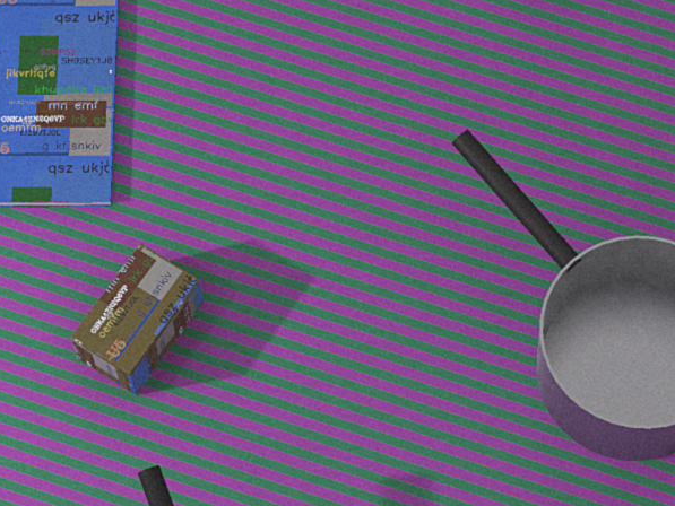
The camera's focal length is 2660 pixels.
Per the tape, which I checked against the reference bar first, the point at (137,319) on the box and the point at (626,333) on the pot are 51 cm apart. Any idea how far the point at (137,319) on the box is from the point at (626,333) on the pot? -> 51 cm
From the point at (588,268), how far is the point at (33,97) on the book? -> 63 cm
